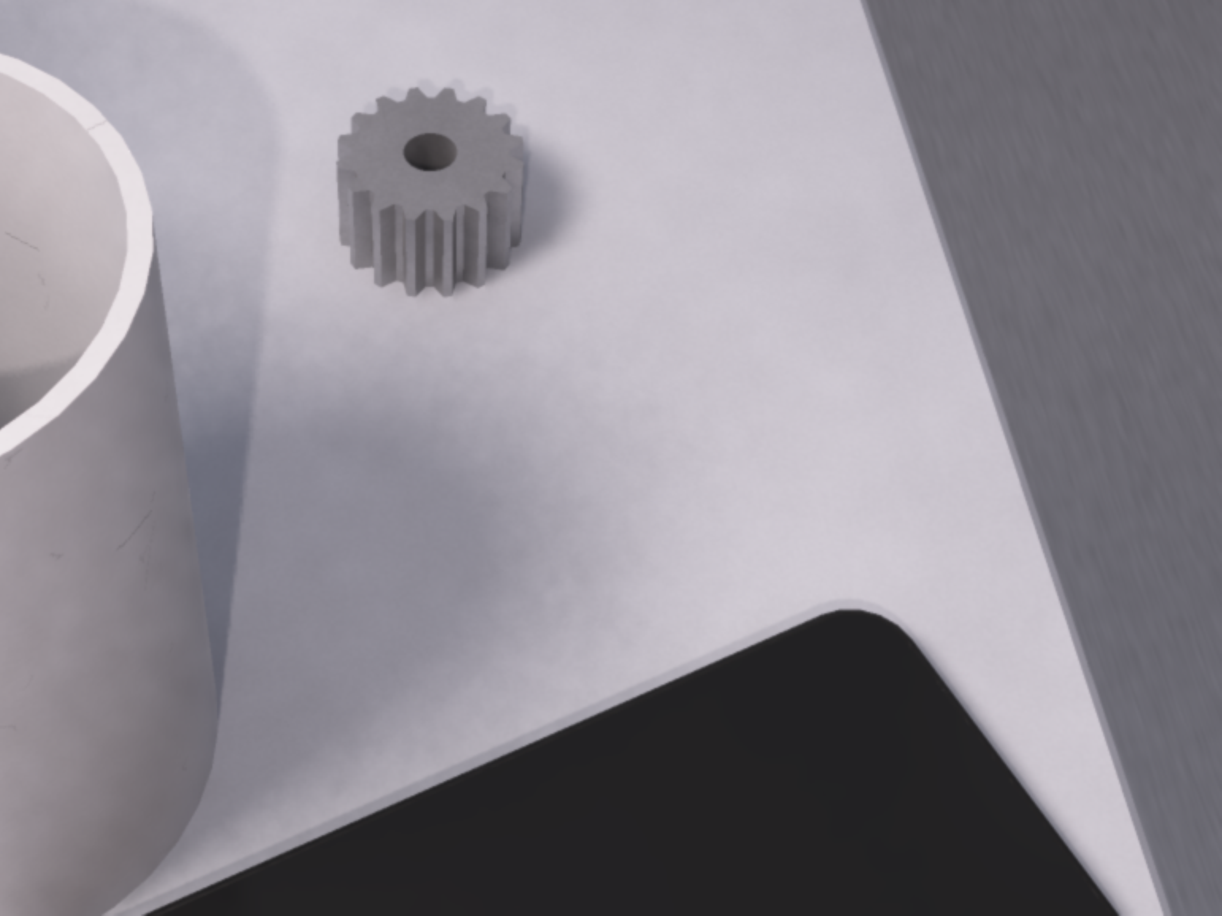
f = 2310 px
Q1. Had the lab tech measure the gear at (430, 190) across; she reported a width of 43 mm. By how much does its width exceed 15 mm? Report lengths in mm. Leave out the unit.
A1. 28

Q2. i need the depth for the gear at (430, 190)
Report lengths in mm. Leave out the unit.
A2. 525

